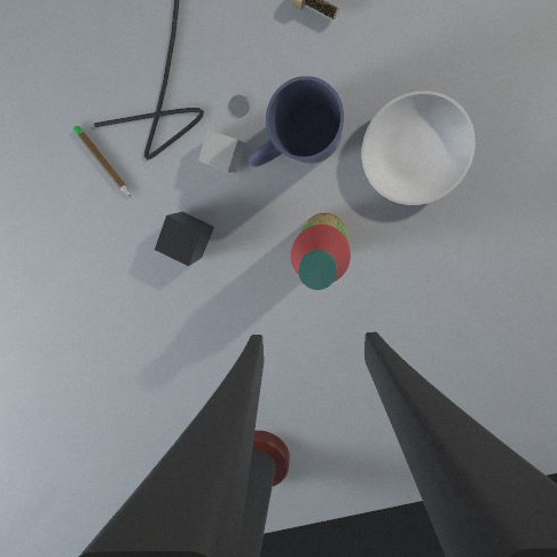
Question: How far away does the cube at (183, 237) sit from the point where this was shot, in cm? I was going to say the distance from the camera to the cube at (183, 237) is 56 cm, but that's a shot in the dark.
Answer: around 42.5 cm

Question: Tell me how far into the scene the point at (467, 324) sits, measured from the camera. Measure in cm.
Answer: around 44.9 cm

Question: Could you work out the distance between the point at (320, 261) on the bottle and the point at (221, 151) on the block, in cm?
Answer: around 20.5 cm

